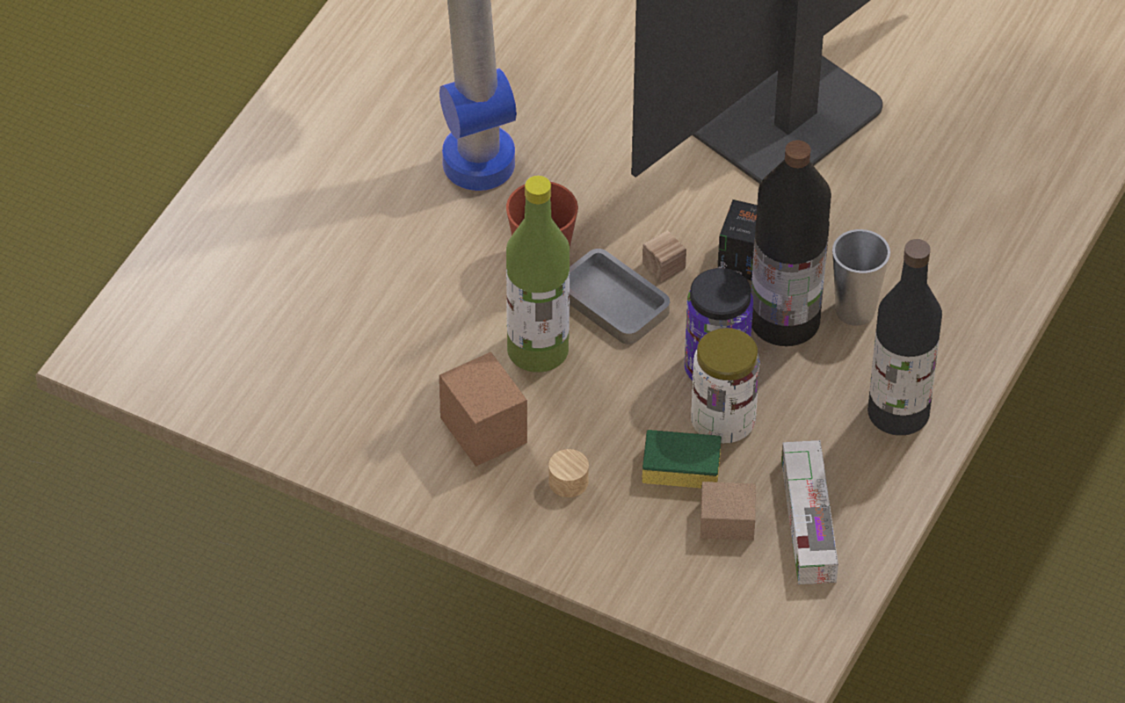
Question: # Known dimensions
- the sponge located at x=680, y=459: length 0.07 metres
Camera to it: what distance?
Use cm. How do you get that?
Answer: True size ≈ 7.0 cm (your figure)
Edge pixels: (643, 456), (719, 462)
Size in the image = √((719 - 643)² + (462 - 456)²) = 76 px
Focal length ≈ 3890 px
Distance = focal length · true size / size in the image = 3890 · 7.0 / 76 = 358.3 cm
